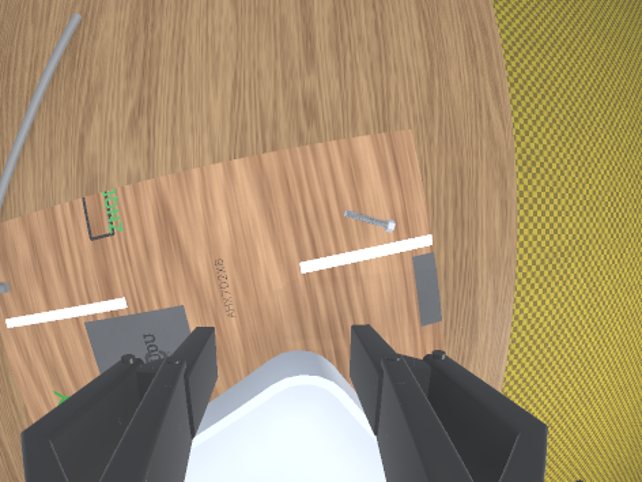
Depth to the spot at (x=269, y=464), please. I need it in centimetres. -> Along the camera's viewing axis, the spot at (x=269, y=464) is 21 cm out.
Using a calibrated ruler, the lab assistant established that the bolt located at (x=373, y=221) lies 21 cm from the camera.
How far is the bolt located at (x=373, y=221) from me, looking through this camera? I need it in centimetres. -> The bolt located at (x=373, y=221) sits 21 cm from the camera.
